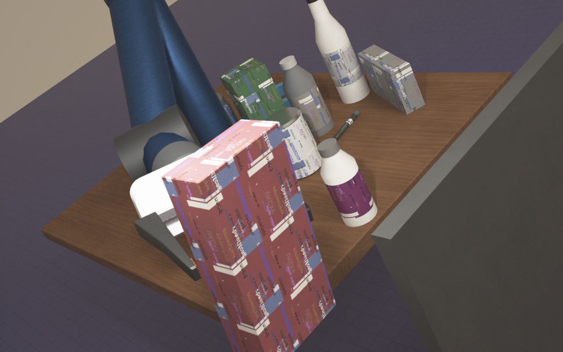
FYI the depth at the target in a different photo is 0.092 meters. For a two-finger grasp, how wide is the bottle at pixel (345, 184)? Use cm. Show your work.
Distance from the camera ≈ 97.3 cm
Edges: (328, 190), (361, 173)
Size in the image = √((361 − 328)² + (190 − 173)²) = 37 px
Focal length ≈ 680 px
Physical size = distance from the camera × size in the image ÷ focal length = 97.3 × 37 ÷ 680 = 5.3 cm
